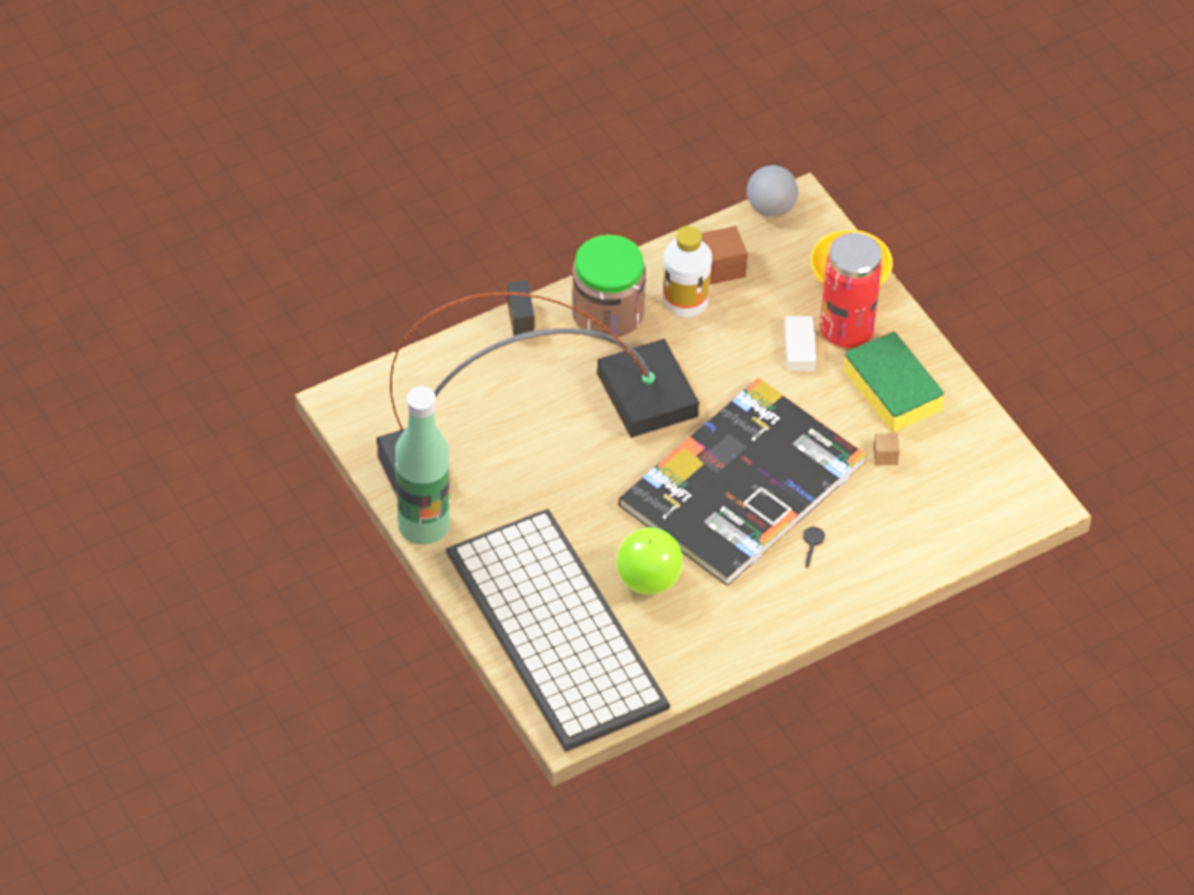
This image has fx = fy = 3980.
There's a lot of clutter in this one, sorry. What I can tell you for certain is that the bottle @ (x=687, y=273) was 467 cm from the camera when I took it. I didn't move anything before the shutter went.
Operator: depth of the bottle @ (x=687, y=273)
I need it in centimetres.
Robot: 467 cm
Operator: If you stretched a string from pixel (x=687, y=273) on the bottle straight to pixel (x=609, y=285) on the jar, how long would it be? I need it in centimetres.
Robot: 10 cm
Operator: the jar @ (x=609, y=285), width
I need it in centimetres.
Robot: 9 cm
